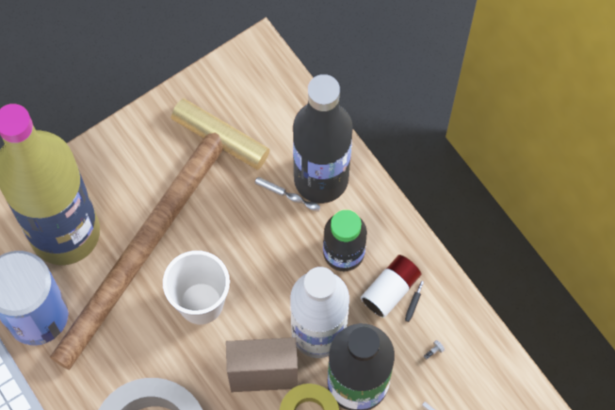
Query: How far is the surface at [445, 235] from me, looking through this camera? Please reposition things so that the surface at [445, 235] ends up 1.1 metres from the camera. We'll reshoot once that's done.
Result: 2.54 metres
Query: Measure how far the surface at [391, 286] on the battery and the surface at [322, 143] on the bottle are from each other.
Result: 0.18 metres
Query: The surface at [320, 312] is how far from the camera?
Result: 1.44 metres
